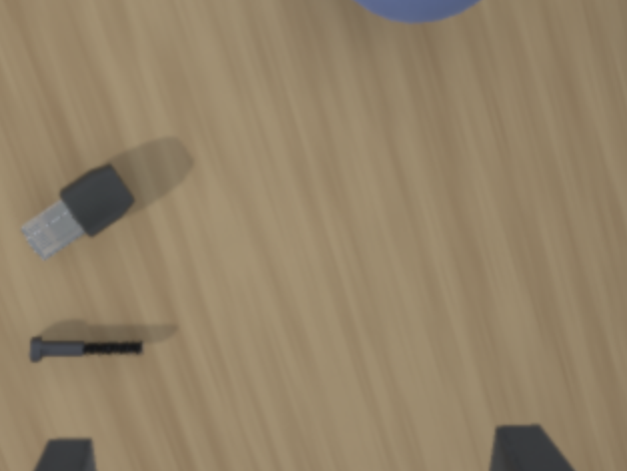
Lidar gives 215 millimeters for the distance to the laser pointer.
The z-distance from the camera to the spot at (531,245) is 268 millimeters.
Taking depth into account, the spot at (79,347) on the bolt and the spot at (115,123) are 70 millimeters apart.
